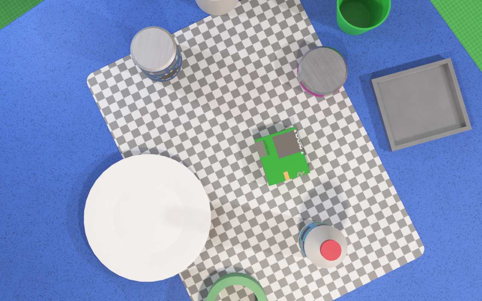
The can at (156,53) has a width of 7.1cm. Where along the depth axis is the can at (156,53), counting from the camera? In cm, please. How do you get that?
True size = 7.1 cm (from the question)
Edges: (138, 66), (175, 42)
Apparent size = sqrt((175 - 138)^2 + (66 - 42)^2) = 44 px
Focal length ≈ 630 px
Distance from the camera = focal length * true size / apparent size = 630 * 7.1 / 44 = 101.7 cm
